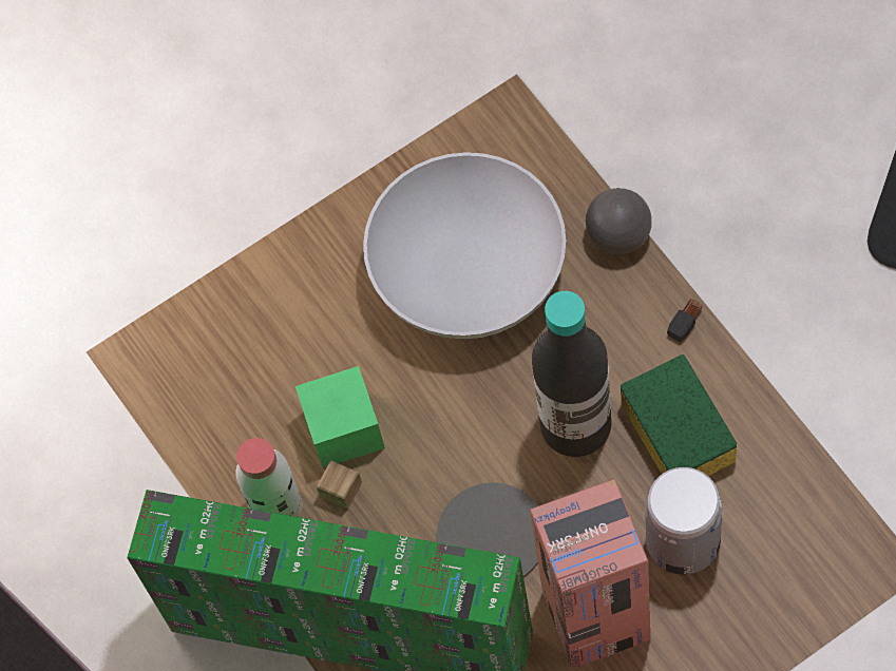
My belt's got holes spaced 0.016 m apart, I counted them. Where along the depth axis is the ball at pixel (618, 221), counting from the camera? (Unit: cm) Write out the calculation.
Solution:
Real span ≈ 5.5 cm
Edge pixels: (586, 221), (651, 221)
Span in the image = 651 - 586 = 65 px
Focal length ≈ 2580 px
Depth = focal length · real span / span in the image = 2580 · 5.5 / 65 = 218.3 cm
